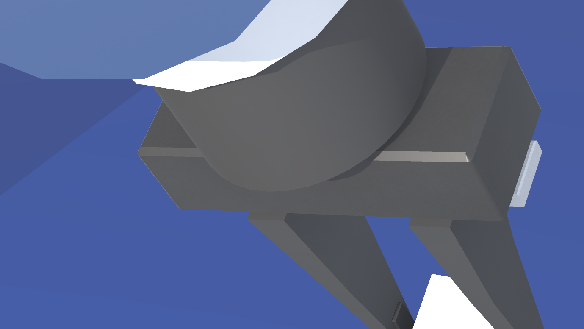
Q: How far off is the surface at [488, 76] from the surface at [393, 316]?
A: approx. 13.2 centimetres
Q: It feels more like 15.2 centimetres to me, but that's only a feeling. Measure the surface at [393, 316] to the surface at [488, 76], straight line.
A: approx. 13.2 centimetres
